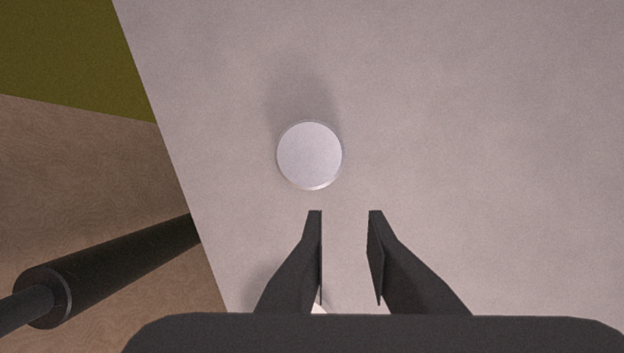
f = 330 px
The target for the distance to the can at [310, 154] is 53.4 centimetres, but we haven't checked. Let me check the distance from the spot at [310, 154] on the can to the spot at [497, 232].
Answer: 25 centimetres.
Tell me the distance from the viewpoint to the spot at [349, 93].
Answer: 41 centimetres.
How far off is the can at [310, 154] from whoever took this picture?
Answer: 38.4 centimetres.
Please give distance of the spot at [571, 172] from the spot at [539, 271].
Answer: 12.5 centimetres.
